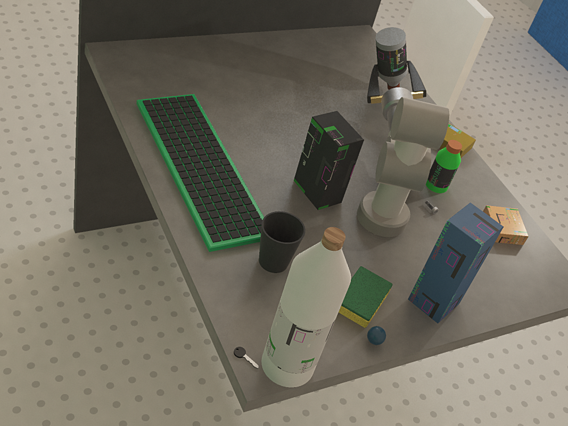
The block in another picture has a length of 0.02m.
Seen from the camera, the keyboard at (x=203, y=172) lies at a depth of 1.53m.
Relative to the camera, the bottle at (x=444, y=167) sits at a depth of 1.61m.
